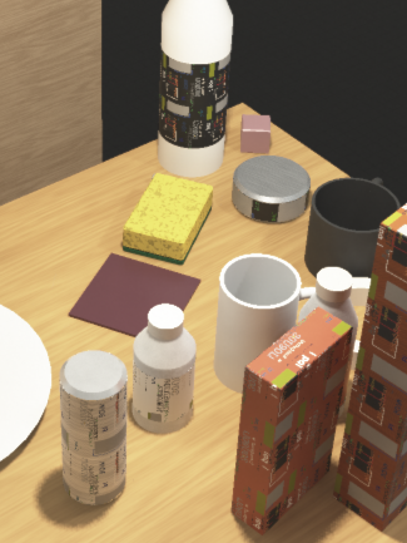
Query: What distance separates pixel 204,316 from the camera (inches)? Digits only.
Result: 46.7
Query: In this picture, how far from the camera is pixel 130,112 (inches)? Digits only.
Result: 117.2
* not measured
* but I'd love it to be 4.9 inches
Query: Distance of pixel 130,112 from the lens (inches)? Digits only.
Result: 117.2
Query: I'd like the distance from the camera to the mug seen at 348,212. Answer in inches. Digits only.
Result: 50
